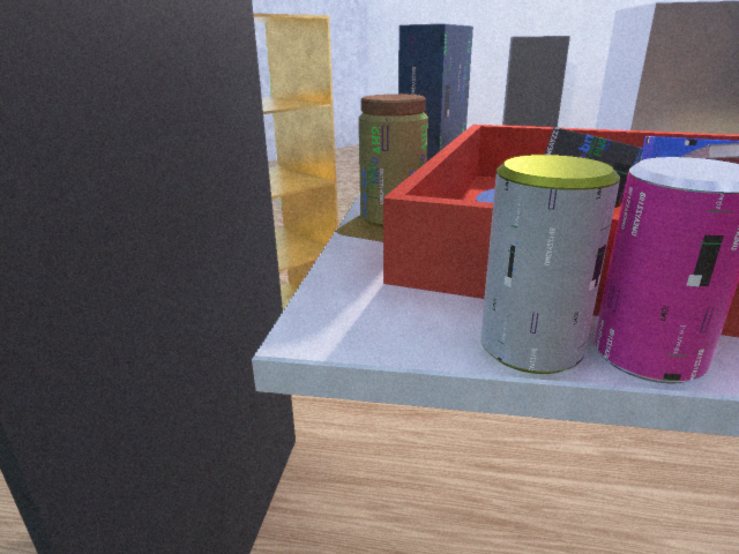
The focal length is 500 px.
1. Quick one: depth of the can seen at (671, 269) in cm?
Looks like 26.8 cm.
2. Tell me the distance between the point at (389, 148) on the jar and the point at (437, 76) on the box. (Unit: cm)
19.7 cm or so.
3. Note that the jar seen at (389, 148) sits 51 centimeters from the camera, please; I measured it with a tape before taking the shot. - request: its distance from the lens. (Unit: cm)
The answer is 51 cm.
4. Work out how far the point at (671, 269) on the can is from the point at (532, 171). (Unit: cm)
I get 9 cm.
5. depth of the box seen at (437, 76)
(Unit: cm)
Depth: 64.5 cm.
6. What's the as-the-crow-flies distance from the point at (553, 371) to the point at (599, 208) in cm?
I get 10.2 cm.
